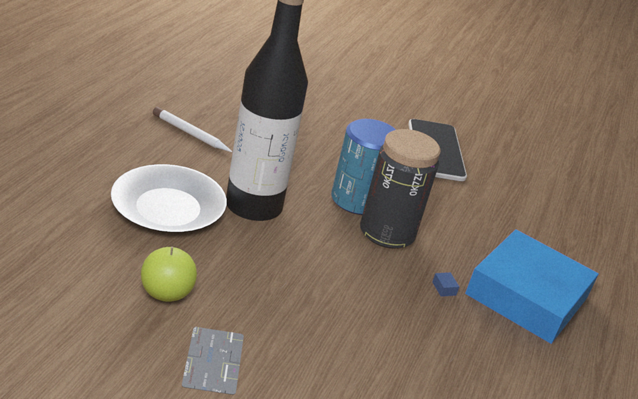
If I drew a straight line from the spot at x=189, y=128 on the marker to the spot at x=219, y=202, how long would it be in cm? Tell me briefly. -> ~18.5 centimeters
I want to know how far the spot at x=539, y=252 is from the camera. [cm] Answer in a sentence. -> I'd estimate 108 centimeters.
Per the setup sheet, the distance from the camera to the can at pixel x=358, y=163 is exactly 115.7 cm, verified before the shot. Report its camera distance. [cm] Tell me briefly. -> Depth: 115.7 centimeters.
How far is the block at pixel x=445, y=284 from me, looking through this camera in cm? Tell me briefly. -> 108.8 centimeters.
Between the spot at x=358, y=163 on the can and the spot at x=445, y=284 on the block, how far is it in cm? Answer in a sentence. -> I get 20.2 centimeters.
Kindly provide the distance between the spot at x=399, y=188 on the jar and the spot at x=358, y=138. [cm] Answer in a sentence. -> It comes to 9.9 centimeters.
